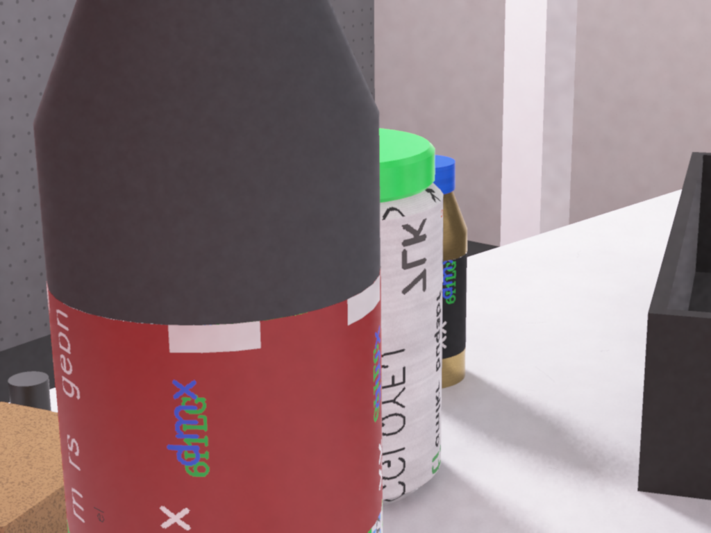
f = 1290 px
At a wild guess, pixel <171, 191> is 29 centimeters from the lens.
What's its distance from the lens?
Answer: 25 centimeters.
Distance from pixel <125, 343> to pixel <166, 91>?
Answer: 5 centimeters.
